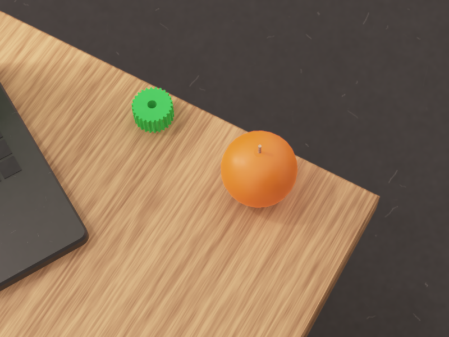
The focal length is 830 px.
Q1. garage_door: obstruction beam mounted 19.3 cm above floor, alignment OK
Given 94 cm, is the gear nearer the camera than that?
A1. yes

